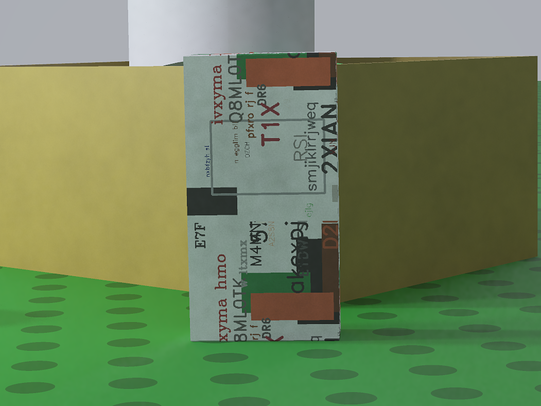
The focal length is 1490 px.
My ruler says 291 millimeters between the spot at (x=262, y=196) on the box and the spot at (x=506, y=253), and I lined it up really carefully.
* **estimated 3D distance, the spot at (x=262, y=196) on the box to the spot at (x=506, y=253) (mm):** 291
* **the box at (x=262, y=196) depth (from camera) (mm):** 727
